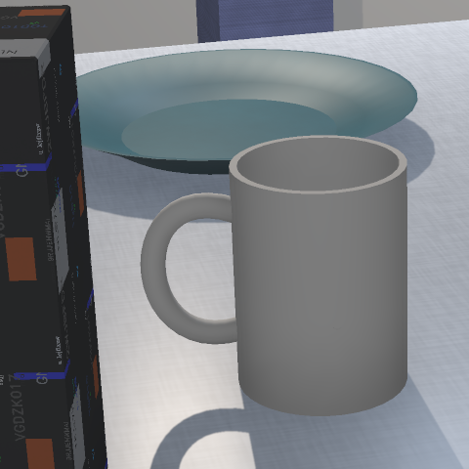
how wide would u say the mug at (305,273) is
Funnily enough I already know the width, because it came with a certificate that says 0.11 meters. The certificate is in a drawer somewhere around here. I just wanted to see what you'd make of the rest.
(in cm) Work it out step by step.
Real size ≈ 11.0 cm (as stated)
Answer: 11.0 cm
